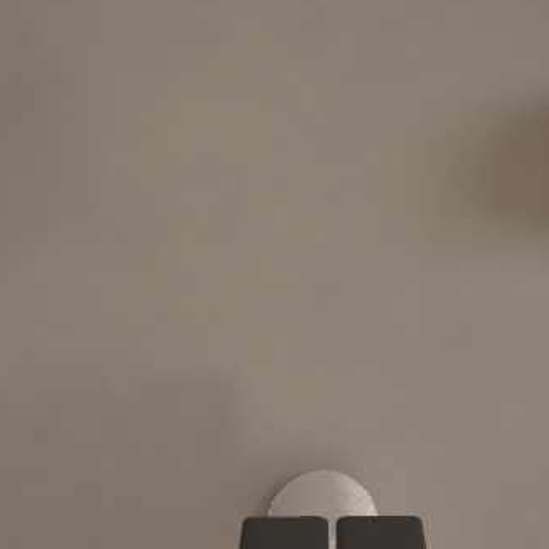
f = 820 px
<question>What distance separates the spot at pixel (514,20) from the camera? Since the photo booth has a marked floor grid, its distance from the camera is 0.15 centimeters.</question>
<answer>That 0.15 centimeters doesn't fit this picture. I'd estimate 19.6 centimeters.</answer>
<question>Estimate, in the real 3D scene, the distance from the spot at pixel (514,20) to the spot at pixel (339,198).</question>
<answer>6.1 centimeters</answer>
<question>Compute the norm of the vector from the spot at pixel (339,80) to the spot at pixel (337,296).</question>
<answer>4.9 centimeters</answer>
